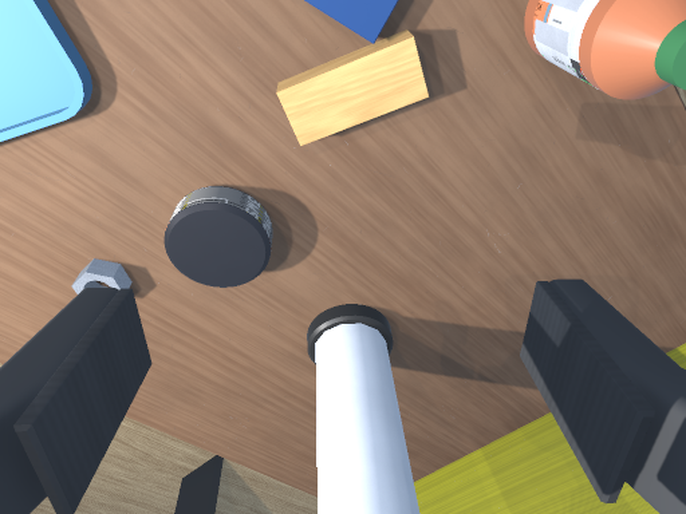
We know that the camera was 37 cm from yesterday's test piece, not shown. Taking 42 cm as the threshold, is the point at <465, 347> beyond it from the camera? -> Yes
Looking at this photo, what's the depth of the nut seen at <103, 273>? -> 39 cm
